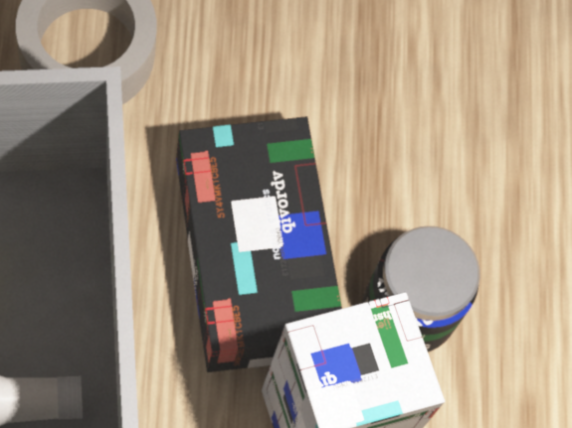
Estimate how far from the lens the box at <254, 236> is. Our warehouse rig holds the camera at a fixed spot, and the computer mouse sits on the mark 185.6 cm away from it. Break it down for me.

Actual size ~ 10.0 cm
Edge pixels: (190, 252), (327, 233)
Apparent size = sqrt((327 - 190)**2 + (252 - 233)**2) = 138 px
Focal length ~ 1670 px
Depth = focal length * actual size / apparent size = 1670 * 10.0 / 138 = 121.0 cm
